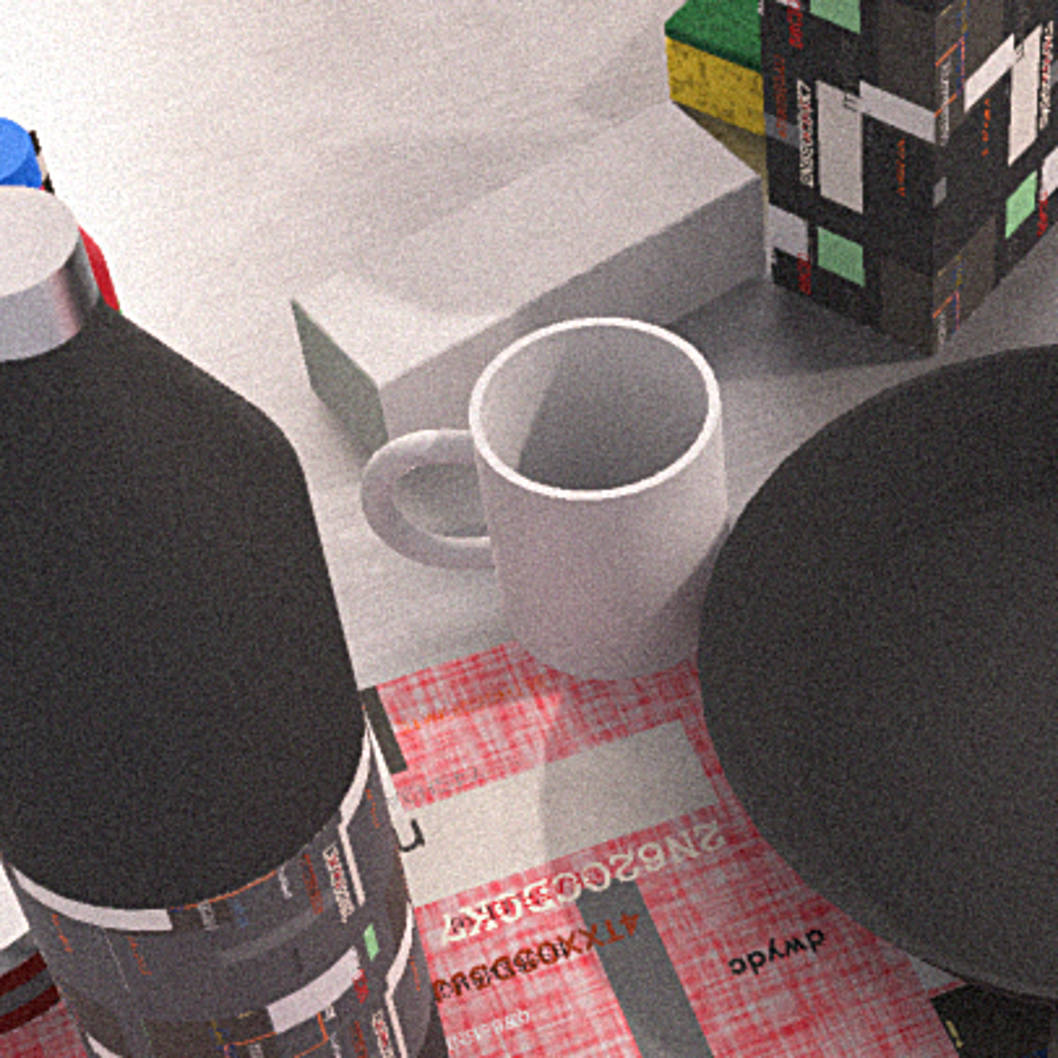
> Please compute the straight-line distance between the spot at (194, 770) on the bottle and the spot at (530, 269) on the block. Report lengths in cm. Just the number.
35.3
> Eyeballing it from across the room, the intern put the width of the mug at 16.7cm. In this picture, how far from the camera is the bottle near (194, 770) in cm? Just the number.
56.7
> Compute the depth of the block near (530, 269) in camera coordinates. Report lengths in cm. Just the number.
88.8
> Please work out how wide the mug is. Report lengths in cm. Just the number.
8.8
